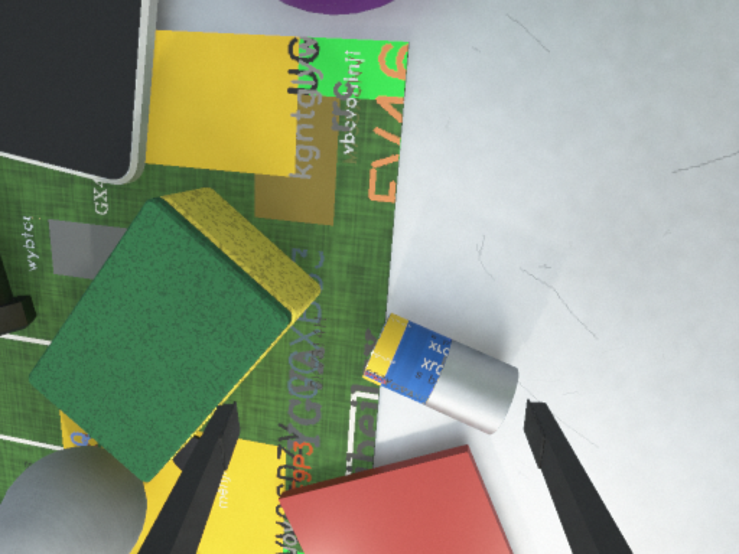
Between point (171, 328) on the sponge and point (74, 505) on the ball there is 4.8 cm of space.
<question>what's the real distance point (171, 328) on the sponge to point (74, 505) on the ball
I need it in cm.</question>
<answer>4.8 cm</answer>
